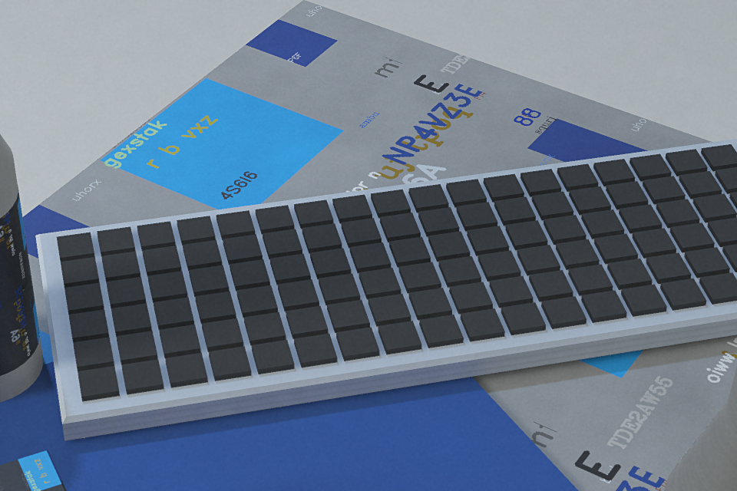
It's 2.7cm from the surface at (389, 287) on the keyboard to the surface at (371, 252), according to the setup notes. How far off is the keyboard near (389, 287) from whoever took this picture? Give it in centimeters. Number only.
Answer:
82.3
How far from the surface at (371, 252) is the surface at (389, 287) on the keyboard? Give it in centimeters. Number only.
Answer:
2.7
